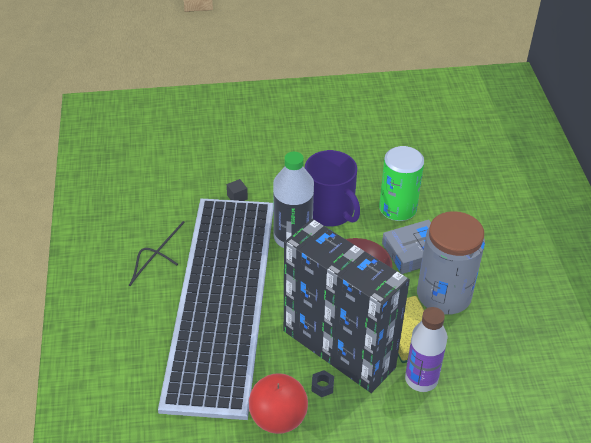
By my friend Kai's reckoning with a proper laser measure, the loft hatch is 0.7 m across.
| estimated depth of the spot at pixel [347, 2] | 3.61 m |
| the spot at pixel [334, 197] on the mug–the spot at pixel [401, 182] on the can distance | 0.11 m |
